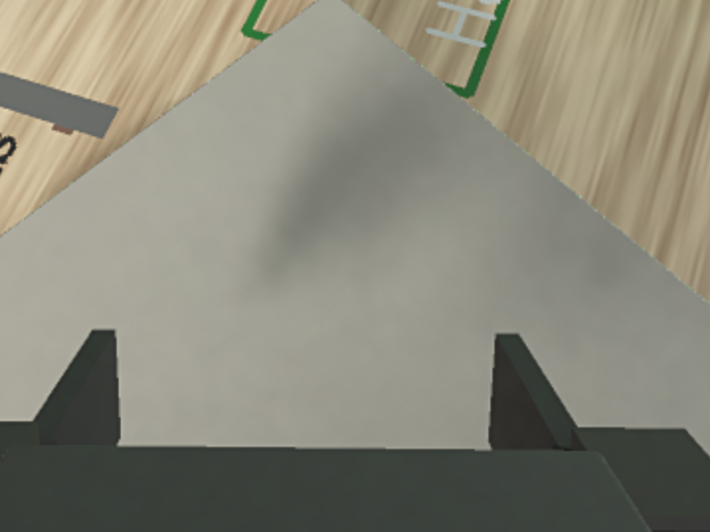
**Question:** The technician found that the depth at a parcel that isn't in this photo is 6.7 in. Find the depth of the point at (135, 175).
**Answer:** 8.8 in

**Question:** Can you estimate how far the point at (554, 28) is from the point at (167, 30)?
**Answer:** 4.7 in

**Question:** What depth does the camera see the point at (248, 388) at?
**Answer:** 7.9 in

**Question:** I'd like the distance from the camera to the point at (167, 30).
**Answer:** 11.3 in

